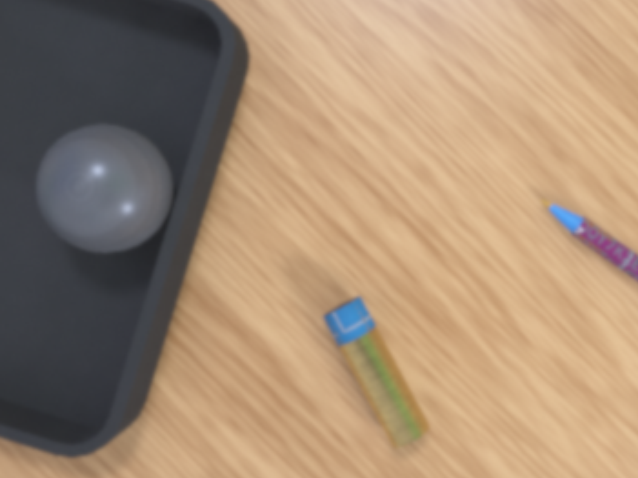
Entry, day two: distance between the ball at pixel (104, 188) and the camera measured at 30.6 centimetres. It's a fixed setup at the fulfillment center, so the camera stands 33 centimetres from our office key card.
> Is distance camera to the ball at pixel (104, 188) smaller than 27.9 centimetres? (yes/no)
No
